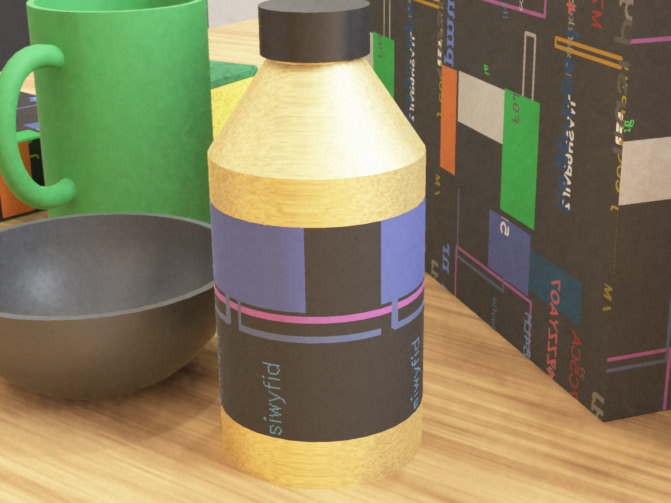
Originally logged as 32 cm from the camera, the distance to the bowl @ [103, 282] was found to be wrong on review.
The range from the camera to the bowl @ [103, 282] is 43 cm.
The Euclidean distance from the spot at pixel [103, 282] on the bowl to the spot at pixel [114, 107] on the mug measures 10 cm.
